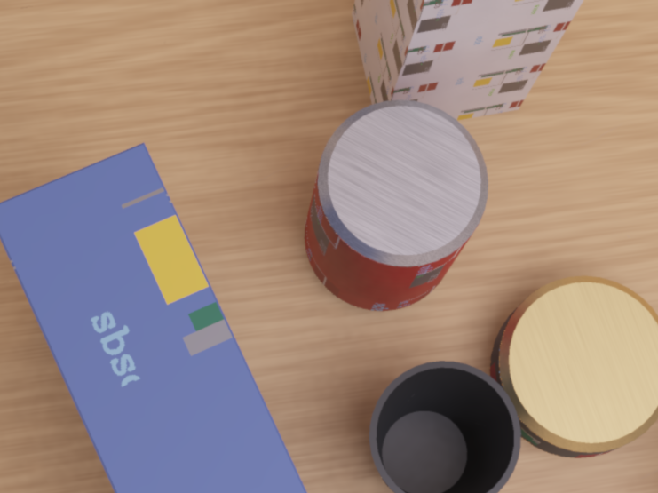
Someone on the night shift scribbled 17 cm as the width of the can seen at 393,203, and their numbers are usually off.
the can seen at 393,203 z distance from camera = 71 cm.
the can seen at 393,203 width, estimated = 7 cm.
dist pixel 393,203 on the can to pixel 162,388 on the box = 16 cm.
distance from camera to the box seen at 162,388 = 60 cm.
